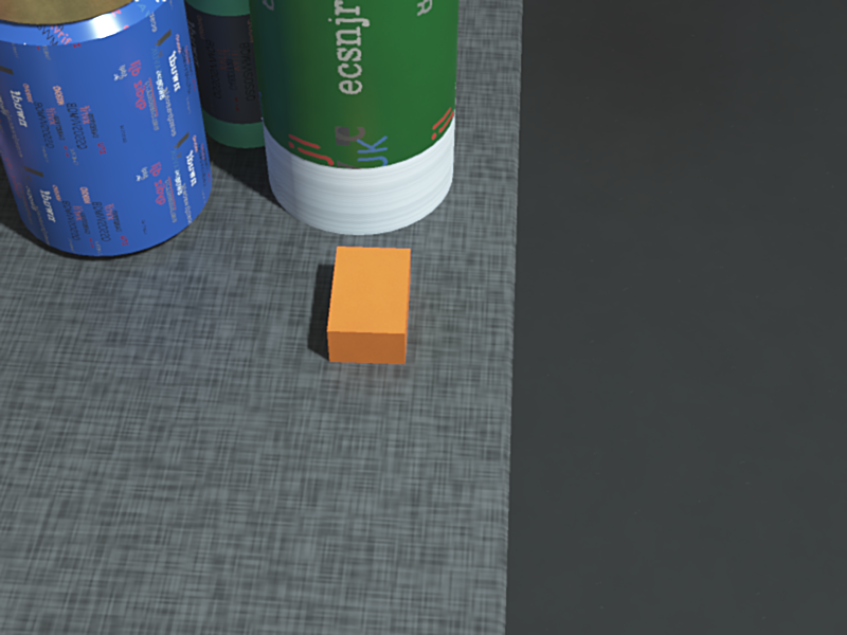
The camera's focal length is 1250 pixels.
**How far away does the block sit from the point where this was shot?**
51.6 centimeters

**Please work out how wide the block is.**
3.2 centimeters

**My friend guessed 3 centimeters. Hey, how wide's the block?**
3.2 centimeters

